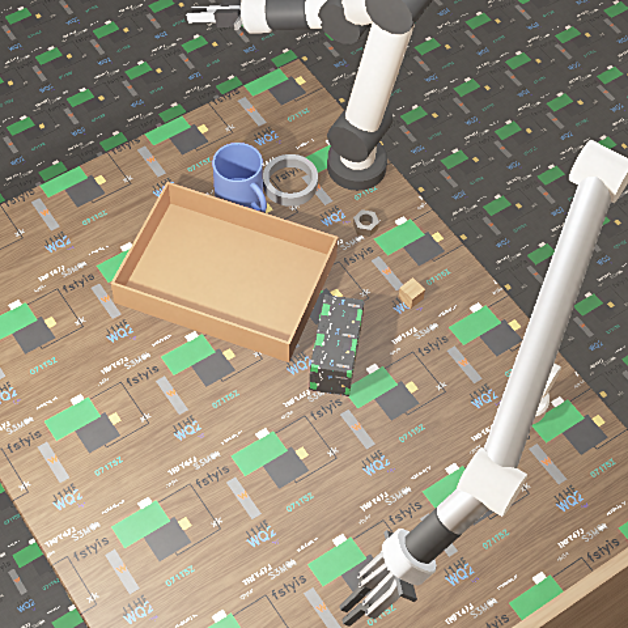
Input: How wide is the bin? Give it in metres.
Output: 0.32 metres
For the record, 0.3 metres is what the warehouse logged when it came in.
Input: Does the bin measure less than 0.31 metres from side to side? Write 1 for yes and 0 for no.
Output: 1
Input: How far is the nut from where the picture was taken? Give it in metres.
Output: 2.08 metres
